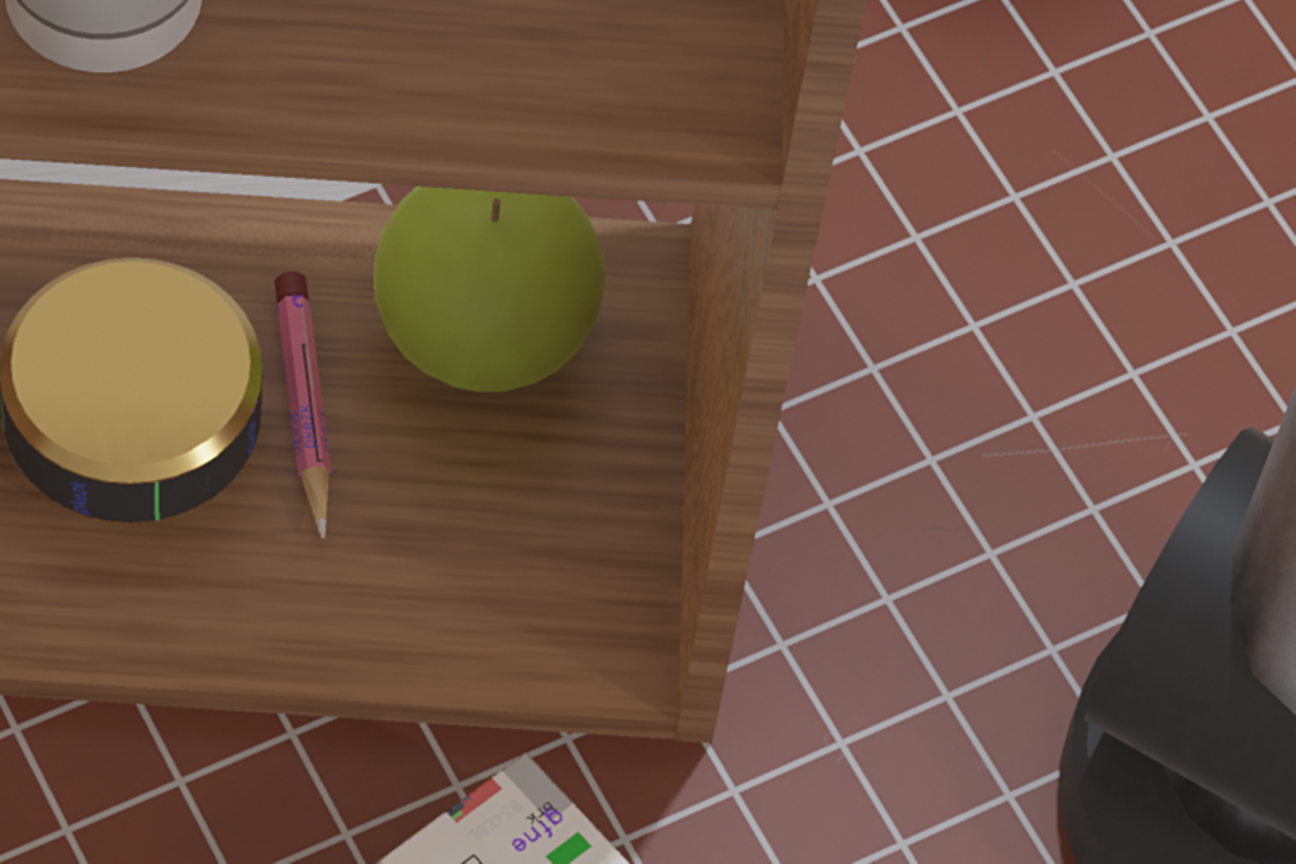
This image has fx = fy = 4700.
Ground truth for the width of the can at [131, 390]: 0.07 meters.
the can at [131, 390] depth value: 1.27 meters
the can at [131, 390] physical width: 0.07 meters
